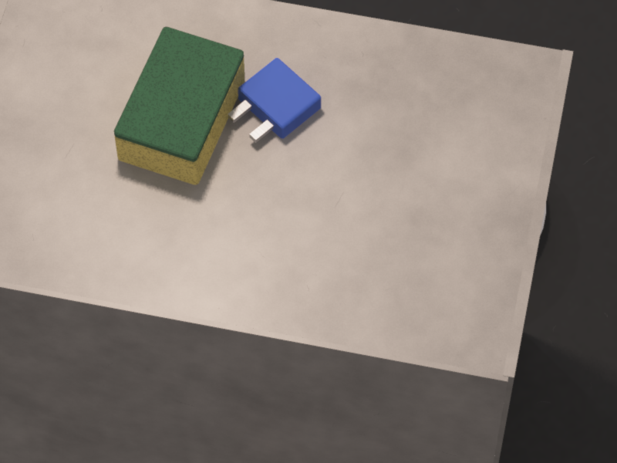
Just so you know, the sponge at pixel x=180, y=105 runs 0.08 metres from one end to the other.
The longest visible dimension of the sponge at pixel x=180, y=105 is 0.08 metres.
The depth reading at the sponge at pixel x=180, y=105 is 1.29 metres.
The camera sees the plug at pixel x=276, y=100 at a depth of 1.31 metres.
